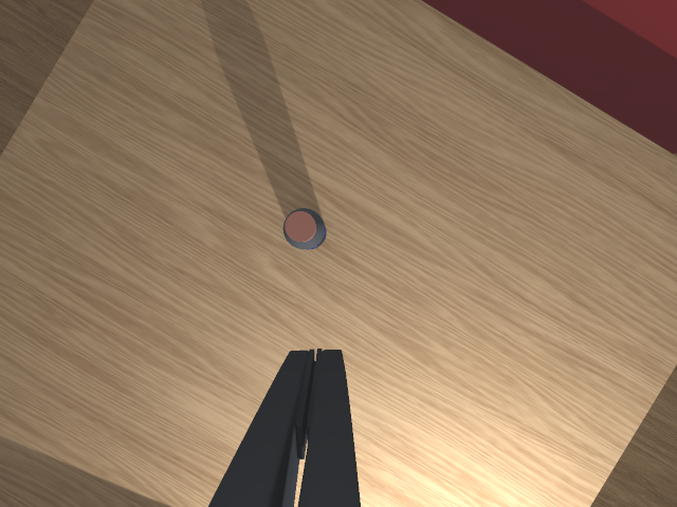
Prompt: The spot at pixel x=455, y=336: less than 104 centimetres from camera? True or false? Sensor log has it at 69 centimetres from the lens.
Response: true

